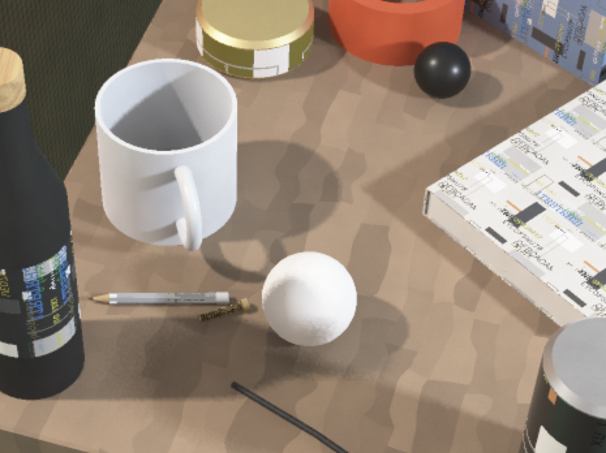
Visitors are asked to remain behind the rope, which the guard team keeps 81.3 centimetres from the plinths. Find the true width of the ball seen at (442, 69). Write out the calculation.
Depth ≈ 105.6 cm
Opposite edges: (417, 82), (468, 57)
Size in the image = √((468 - 417)² + (82 - 57)²) = 57 px
Focal length ≈ 1530 px
Physical size = depth × size in the image / focal length = 105.6 × 57 / 1530 = 3.9 cm
